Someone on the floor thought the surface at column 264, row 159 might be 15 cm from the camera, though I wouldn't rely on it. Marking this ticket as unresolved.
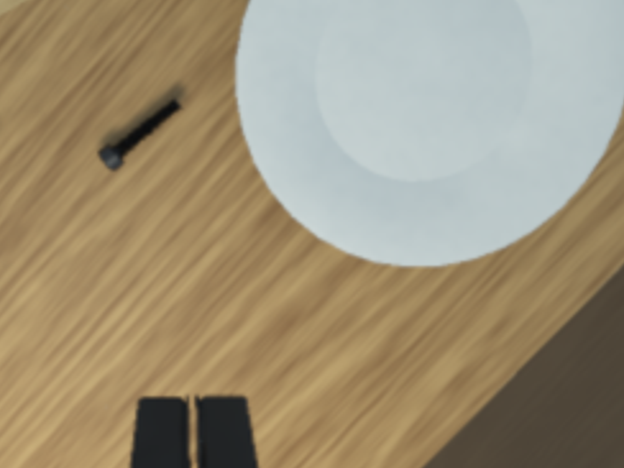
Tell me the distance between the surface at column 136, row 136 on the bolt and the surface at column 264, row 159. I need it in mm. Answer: Approx. 73 mm
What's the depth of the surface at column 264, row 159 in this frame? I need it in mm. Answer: Approx. 337 mm
